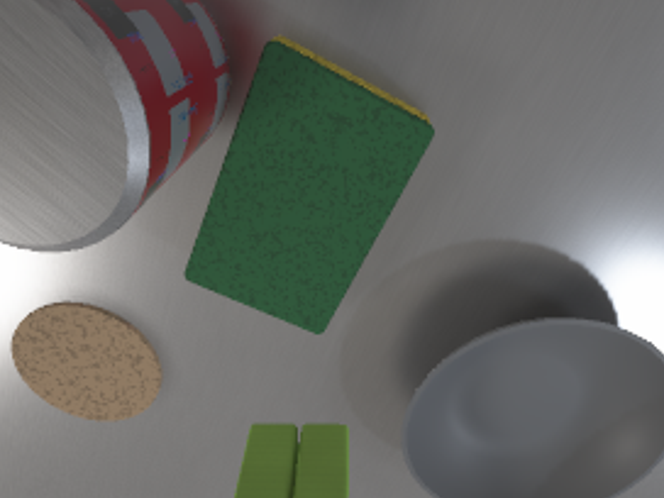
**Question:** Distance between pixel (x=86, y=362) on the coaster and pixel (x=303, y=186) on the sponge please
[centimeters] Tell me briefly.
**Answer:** I get 17.7 centimeters.

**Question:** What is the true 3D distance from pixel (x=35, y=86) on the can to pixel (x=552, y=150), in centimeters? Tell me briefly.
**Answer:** That's roughly 20.4 centimeters.

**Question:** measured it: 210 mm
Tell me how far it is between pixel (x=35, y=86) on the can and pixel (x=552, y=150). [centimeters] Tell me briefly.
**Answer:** You said it's 21 centimeters.

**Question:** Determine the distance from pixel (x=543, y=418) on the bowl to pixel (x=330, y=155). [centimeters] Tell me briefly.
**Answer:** Straight line: 21.4 centimeters.

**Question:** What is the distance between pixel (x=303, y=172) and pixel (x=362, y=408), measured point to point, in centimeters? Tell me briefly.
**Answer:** It comes to 16.4 centimeters.

